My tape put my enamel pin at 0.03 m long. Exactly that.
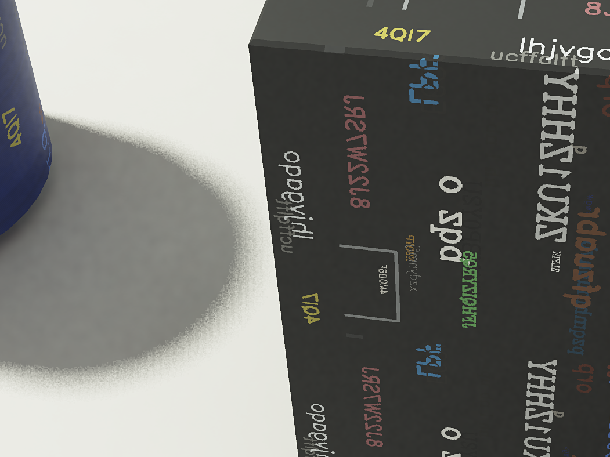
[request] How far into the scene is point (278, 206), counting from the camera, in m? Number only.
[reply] 0.286
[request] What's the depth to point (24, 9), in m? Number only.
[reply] 0.49
